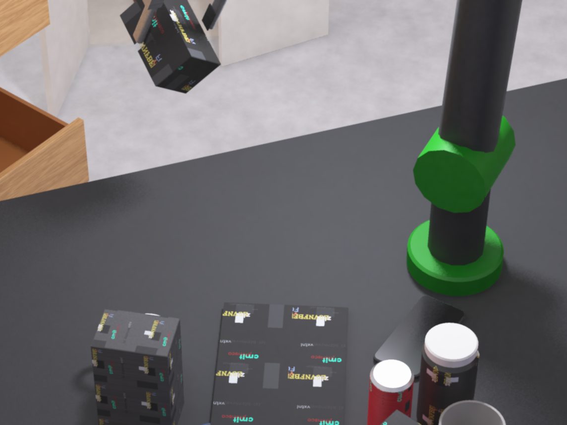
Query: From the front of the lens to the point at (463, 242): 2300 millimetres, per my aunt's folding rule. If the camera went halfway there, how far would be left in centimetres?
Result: 115
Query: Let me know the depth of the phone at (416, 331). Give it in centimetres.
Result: 227
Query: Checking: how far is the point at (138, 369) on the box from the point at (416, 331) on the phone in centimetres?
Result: 41
